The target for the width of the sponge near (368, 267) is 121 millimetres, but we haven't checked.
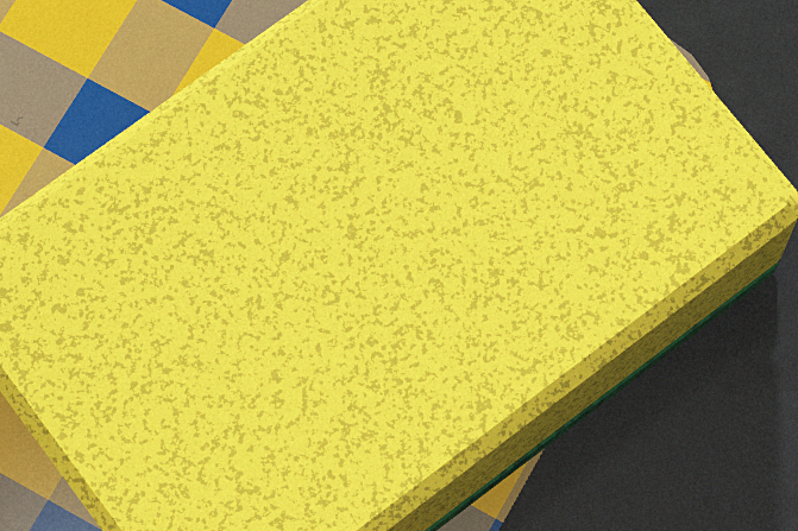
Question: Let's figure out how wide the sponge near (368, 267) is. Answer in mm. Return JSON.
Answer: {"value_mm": 66}

